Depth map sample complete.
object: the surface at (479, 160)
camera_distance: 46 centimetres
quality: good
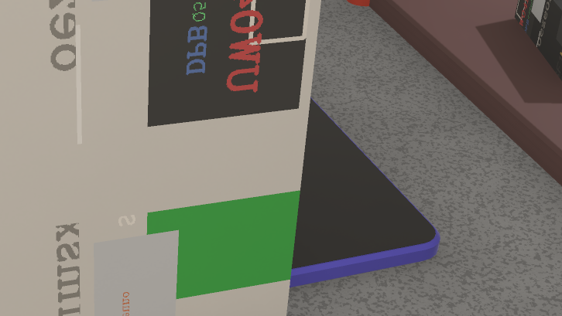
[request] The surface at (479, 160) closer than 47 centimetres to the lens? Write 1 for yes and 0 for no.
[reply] 1
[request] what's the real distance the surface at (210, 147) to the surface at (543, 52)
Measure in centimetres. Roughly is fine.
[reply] It comes to 29 centimetres.
